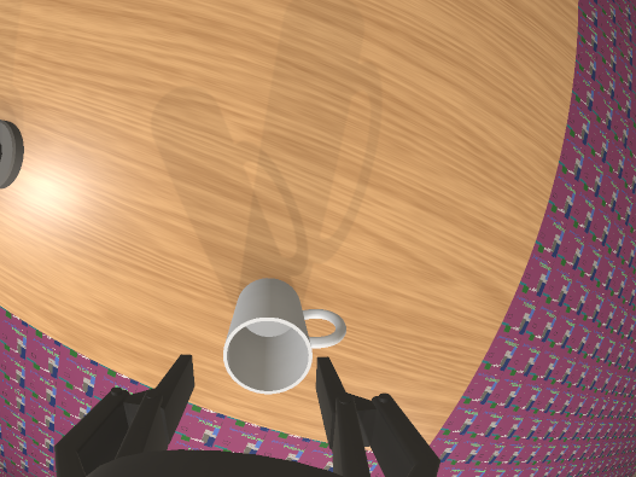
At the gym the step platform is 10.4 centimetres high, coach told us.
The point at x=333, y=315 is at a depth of 32.7 centimetres.
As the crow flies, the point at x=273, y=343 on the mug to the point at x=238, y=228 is 12.7 centimetres.
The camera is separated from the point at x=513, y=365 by 130.1 centimetres.
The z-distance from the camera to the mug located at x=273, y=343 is 35.1 centimetres.
